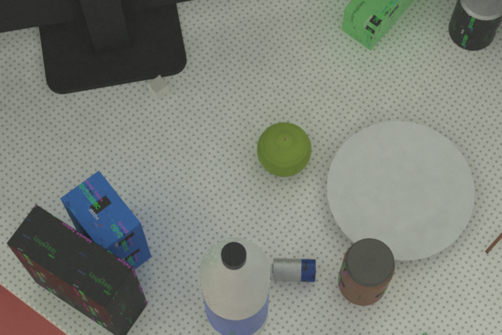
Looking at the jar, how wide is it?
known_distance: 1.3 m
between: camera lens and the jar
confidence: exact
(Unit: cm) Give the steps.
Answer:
Distance from the camera ~ 130.0 cm (from the question)
Endpoints: (342, 261), (389, 282)
Span in the image = sqrt((389 - 342)**2 + (282 - 261)**2) = 51 px
Focal length ~ 1090 px
Actual span = distance from the camera * span in the image / focal length = 130.0 * 51 / 1090 = 6.1 cm
